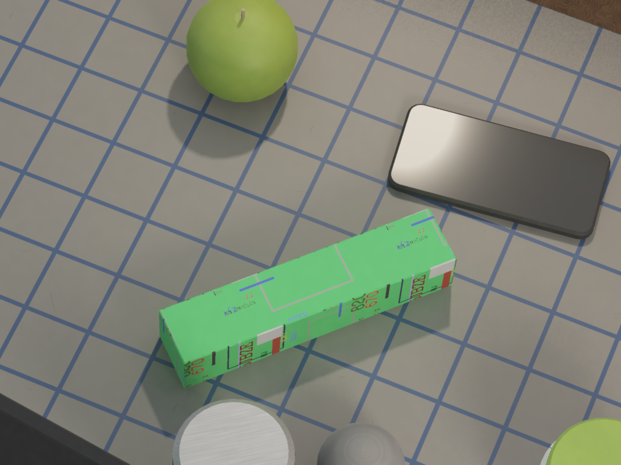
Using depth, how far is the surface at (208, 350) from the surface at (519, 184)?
My estimate is 0.26m.
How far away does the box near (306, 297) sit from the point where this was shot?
Estimated at 1.59m.
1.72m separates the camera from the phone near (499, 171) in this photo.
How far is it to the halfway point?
That comes to 0.86m.
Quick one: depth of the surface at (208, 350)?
1.61m from the camera.
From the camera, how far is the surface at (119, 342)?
Depth: 1.65m.
